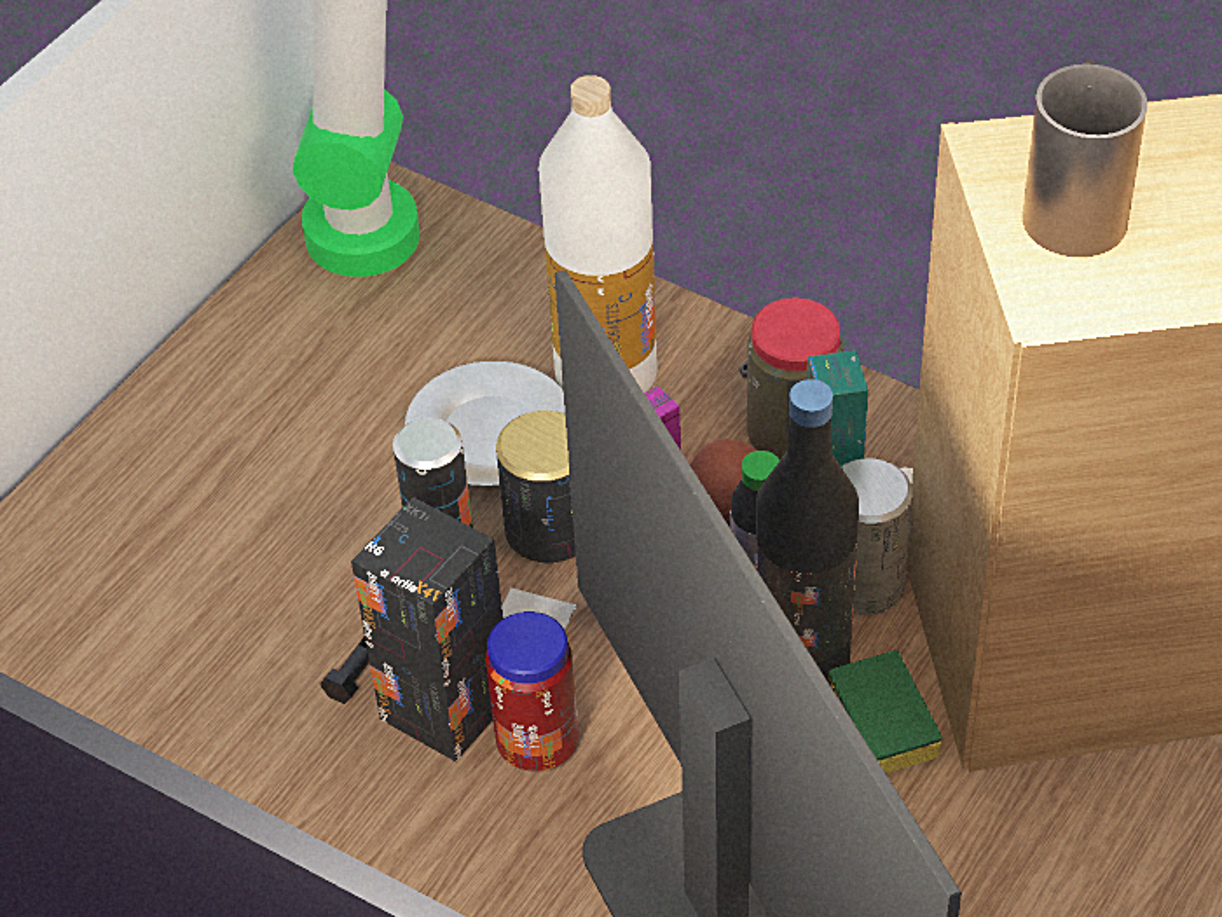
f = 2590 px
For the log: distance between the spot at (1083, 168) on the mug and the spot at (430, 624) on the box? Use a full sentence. Measured in 3D, the distance from the spot at (1083, 168) on the mug to the spot at (430, 624) on the box is 1.9 ft.
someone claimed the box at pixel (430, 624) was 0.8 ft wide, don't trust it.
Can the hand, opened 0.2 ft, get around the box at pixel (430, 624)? No
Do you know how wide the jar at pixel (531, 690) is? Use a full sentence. In reality, the jar at pixel (531, 690) is 0.2 ft wide.
